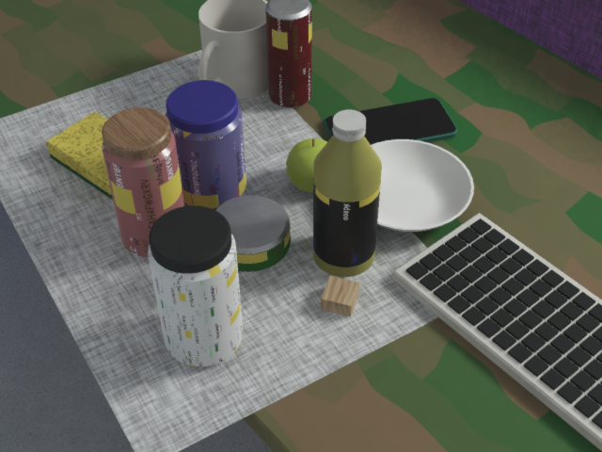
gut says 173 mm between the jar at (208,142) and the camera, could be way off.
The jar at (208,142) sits 911 mm from the camera.
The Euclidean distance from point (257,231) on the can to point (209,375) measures 161 mm.
